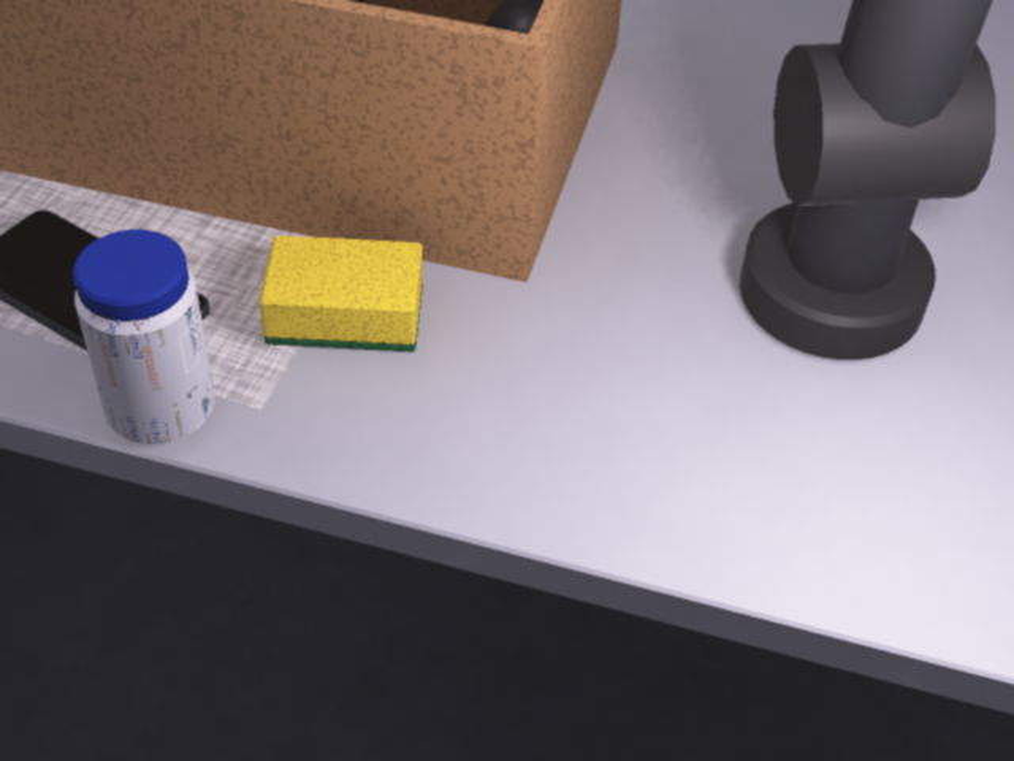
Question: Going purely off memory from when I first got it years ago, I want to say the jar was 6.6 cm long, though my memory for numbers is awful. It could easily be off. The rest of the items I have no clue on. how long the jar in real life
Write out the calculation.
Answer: Distance: about 74.7 cm
Edge pixels: (119, 232), (171, 440)
Size in the image = sqrt((171 - 119)^2 + (440 - 232)^2) = 214 px
Focal length: about 1430 px
Real size = distance * size in the image / focal length = 74.7 * 214 / 1430 = 11.2 cm
